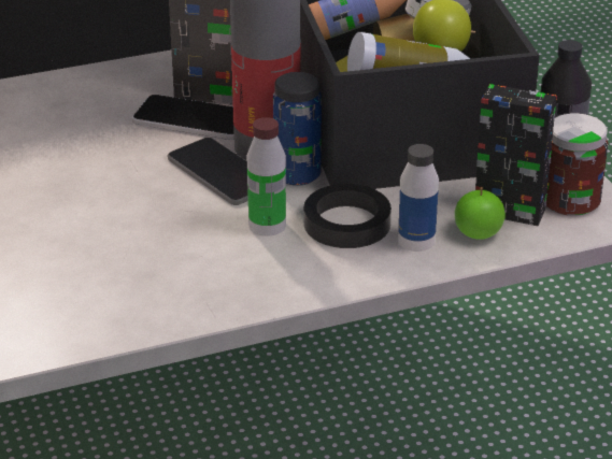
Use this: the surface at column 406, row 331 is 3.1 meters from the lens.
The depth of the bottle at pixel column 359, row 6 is 2.33 meters.
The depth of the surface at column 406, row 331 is 3.1 meters.
